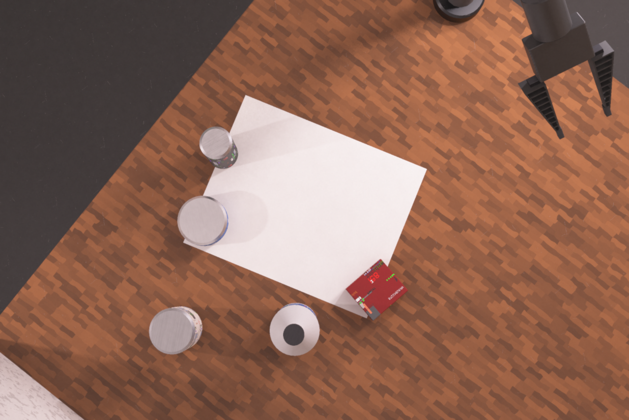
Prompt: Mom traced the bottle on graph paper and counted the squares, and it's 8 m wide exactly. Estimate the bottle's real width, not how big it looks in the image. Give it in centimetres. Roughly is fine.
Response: That 8 m doesn't fit this picture. I'd estimate 8 cm.

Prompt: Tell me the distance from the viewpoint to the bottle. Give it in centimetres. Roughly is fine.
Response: 127 cm.

